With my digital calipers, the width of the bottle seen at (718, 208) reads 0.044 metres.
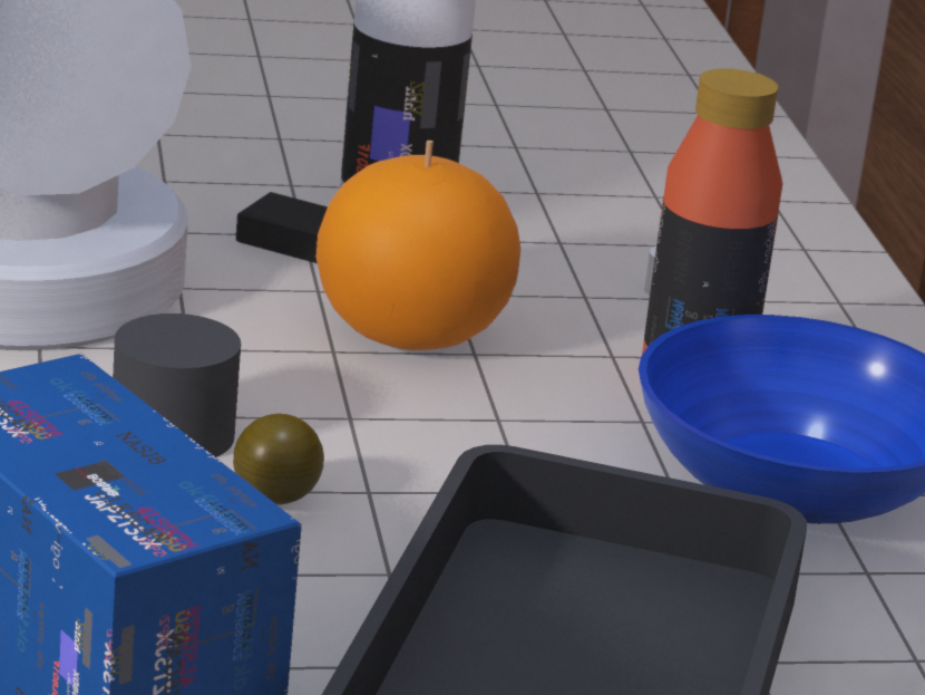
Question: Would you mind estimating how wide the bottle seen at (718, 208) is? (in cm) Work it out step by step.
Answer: Physical size = 4.4 cm (your figure)
There's nothing to calculate: the width is 4.4 cm.
